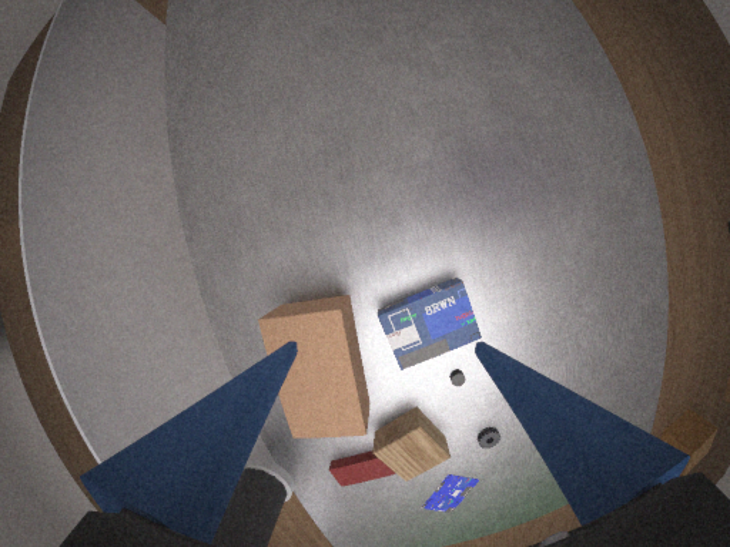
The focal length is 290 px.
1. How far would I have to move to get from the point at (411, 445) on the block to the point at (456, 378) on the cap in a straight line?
3.5 inches
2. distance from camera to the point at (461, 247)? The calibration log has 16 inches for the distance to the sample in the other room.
11.3 inches
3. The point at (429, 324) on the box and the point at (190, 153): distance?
13.6 inches
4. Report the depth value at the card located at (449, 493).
12.8 inches
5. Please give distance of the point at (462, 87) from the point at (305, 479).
21.5 inches
